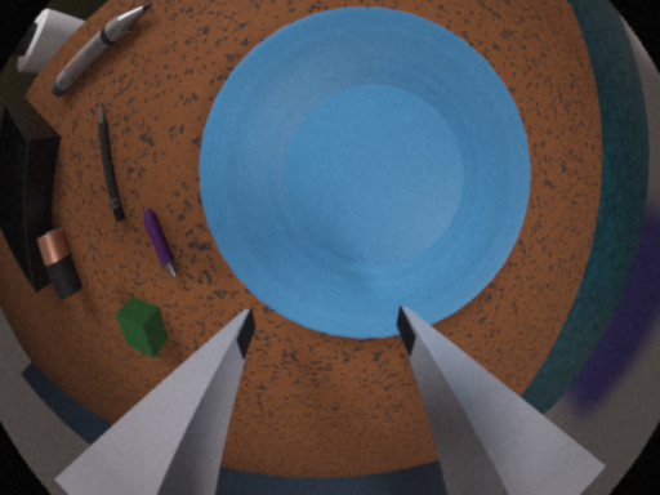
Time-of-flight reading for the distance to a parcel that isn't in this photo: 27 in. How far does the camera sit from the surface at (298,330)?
6 in.

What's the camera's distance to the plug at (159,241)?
4 in.

